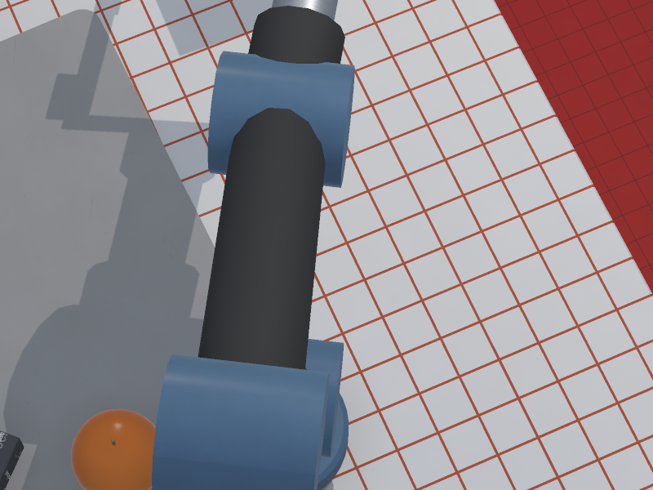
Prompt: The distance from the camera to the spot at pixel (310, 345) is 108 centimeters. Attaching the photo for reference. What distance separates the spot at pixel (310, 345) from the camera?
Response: 108 centimeters

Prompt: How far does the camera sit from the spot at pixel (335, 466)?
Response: about 115 centimeters

